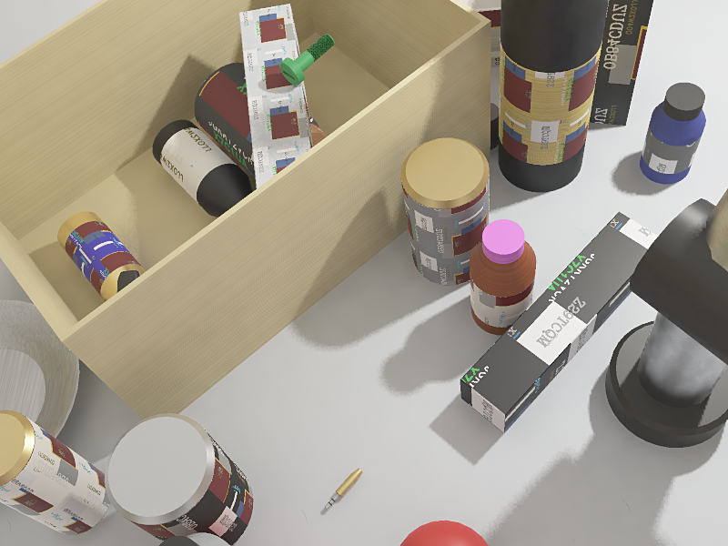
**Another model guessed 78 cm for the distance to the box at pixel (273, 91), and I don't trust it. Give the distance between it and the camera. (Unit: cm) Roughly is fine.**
67 cm

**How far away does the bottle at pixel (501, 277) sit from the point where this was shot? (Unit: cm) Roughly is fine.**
59 cm

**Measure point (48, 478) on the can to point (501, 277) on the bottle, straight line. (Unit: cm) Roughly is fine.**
34 cm

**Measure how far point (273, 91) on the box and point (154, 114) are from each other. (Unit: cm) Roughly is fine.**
17 cm

